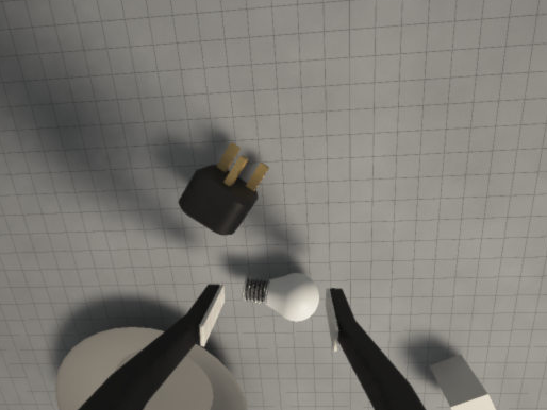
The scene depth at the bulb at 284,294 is 0.178 m.
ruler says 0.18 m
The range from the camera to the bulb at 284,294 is 0.18 m.
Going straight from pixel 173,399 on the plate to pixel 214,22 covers 0.296 m.
